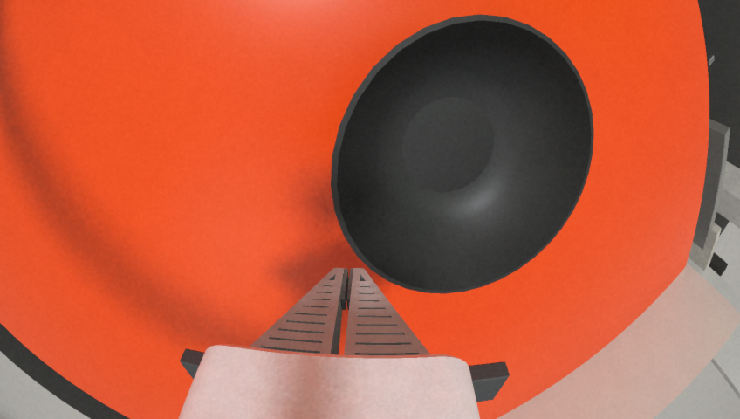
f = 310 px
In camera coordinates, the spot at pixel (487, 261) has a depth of 21 centimetres.
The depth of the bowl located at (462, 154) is 21 centimetres.
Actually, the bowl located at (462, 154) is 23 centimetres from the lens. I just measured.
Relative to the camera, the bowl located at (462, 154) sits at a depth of 23 centimetres.
